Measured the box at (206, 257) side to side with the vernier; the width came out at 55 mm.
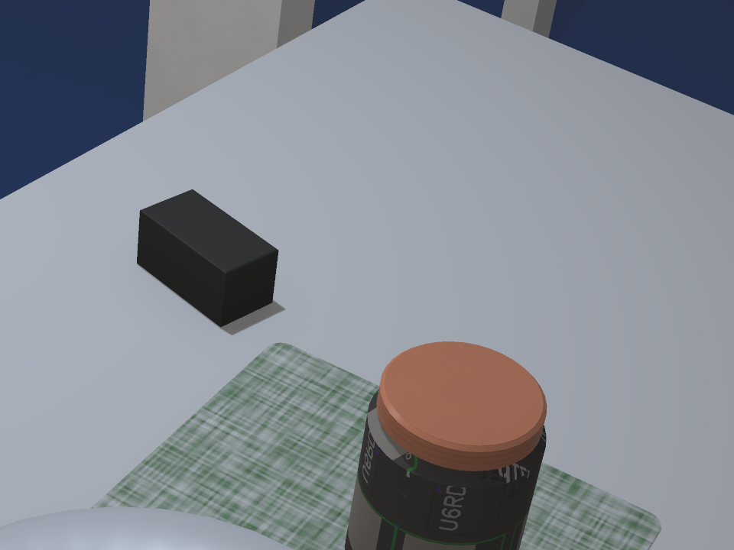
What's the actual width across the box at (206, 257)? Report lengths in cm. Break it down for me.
True span ~ 5.5 cm, as given
So the width is 5.5 cm.
